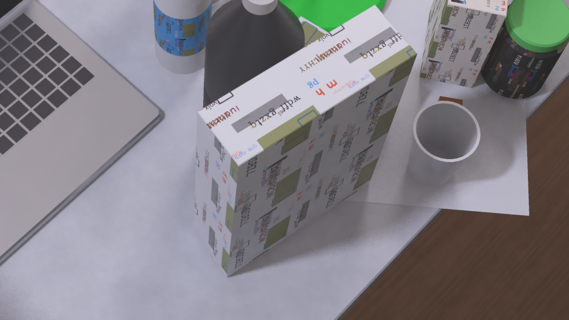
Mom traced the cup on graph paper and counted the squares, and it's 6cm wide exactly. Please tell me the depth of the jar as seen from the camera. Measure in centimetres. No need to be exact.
107cm.
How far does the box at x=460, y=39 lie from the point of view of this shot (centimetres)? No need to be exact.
108cm.
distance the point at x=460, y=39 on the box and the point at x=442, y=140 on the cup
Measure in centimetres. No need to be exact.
10cm.
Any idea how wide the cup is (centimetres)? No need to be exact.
6cm.
